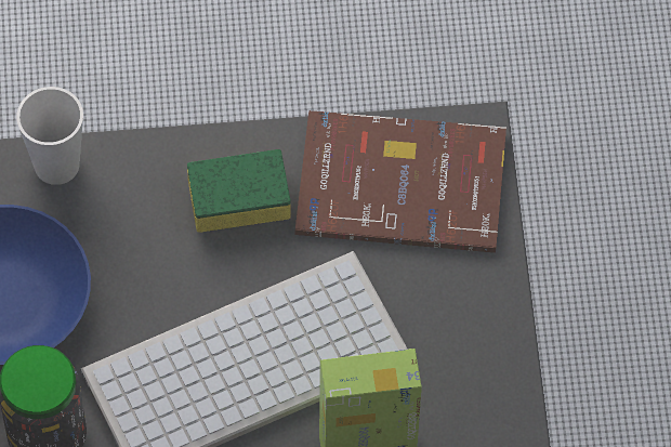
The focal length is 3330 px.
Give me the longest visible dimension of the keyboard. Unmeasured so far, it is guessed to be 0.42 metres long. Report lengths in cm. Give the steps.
Distance ~ 329.7 cm
Edges: (108, 425), (382, 305)
Span in the image = sqrt((382 - 108)**2 + (425 - 305)**2) = 299 px
Physical span = distance * span in the image / focal length = 329.7 * 299 / 3330 = 29.6 cm
